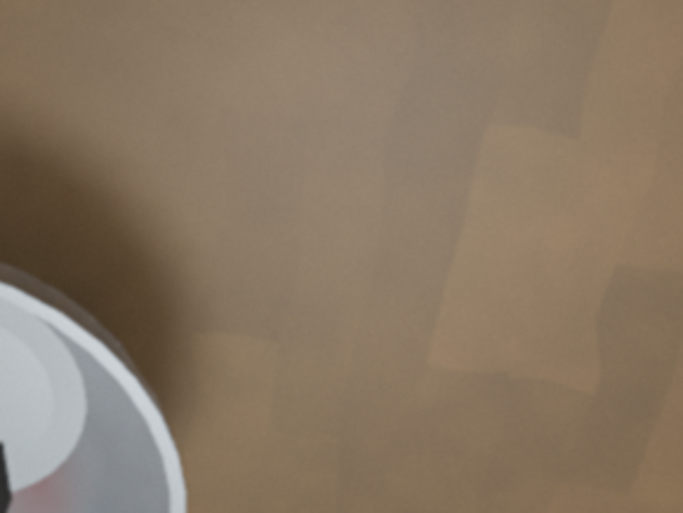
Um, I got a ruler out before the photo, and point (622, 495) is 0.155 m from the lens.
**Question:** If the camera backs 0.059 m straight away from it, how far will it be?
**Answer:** 0.214 m

